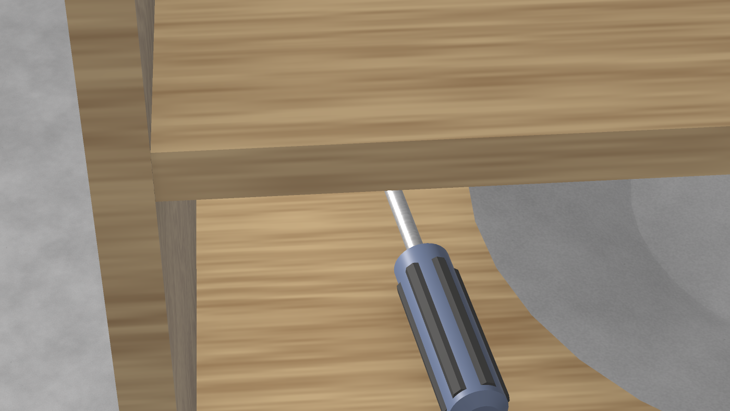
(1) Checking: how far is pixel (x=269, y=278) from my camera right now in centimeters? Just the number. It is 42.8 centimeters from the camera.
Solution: 42.8
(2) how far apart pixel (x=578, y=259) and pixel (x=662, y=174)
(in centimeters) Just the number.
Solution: 13
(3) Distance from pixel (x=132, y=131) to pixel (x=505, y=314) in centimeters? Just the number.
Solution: 16.2
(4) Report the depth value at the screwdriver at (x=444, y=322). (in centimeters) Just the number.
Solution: 39.7
